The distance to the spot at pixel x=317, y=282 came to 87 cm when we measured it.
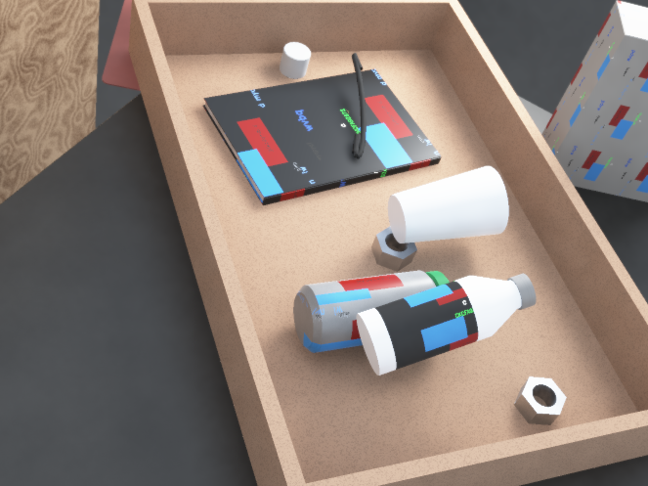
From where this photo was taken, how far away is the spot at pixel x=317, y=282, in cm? 87
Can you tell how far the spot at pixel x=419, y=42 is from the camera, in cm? 114.9
